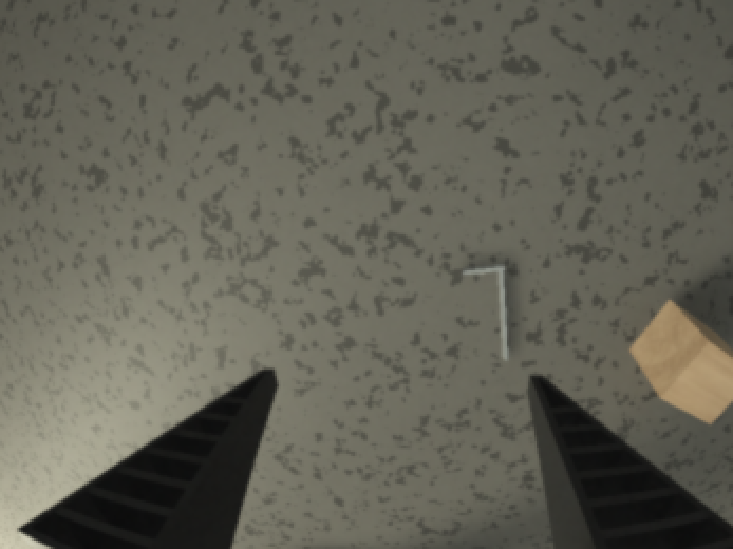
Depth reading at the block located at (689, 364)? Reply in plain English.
The scene depth at the block located at (689, 364) is 13.6 centimetres.
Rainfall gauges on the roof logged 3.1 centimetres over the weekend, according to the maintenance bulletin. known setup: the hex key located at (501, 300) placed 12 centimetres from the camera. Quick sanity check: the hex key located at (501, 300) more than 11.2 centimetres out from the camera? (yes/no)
Yes.
